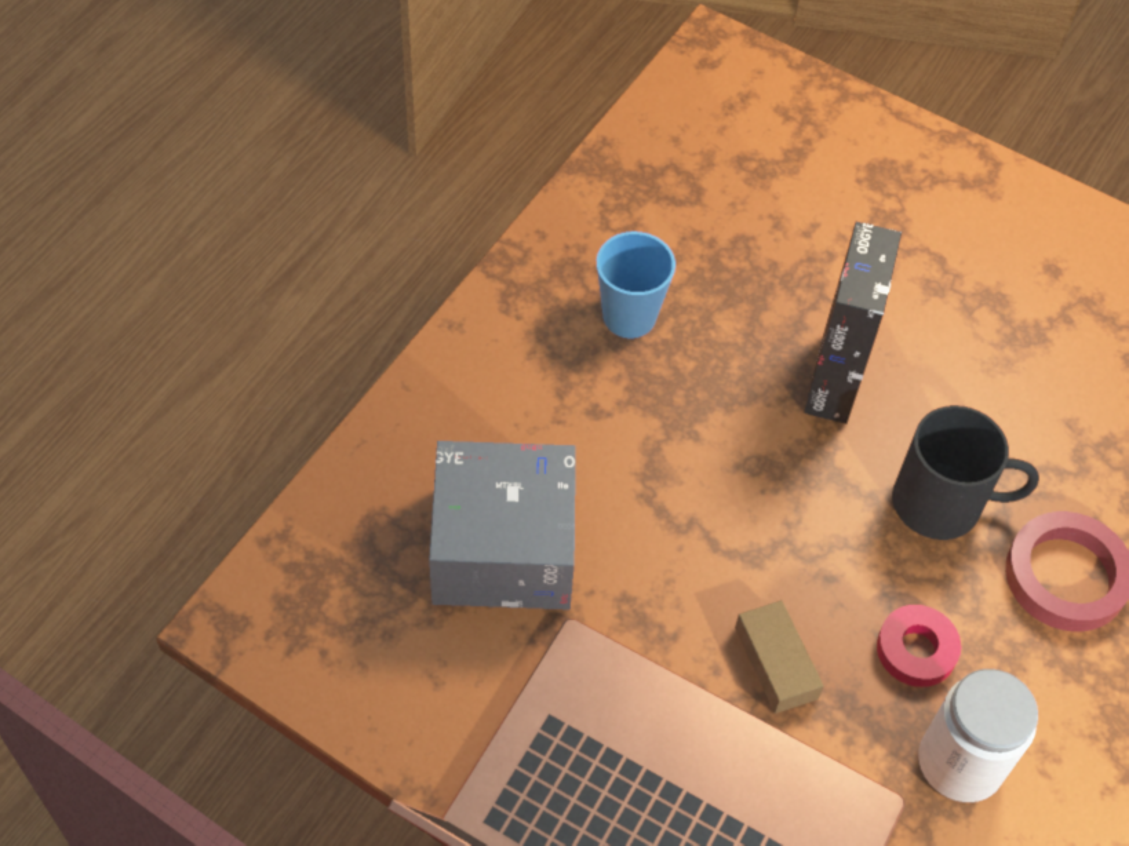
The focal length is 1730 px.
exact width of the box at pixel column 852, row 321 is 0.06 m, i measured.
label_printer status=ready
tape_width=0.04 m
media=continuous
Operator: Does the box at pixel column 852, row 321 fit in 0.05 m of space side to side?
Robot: no
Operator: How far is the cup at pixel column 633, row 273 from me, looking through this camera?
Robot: approximately 2.32 m
